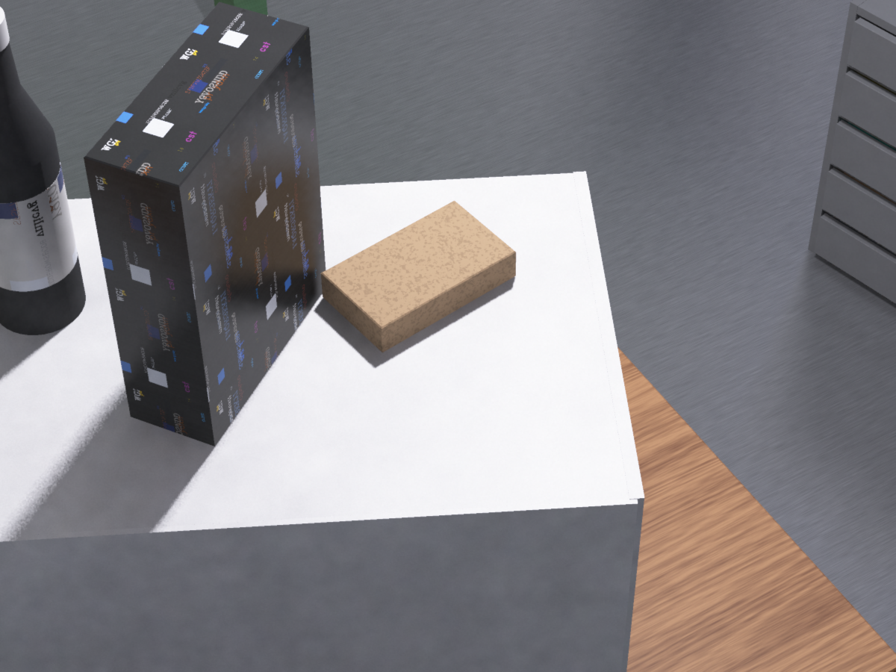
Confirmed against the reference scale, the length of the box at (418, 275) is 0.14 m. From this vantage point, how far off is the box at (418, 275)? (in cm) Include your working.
Actual size = 14.0 cm, as given
Opposite edges: (344, 317), (491, 232)
Size in the image = √((491 - 344)² + (317 - 232)²) = 170 px
Focal length ≈ 2010 px
Depth = focal length · actual size / size in the image = 2010 · 14.0 / 170 = 165.5 cm
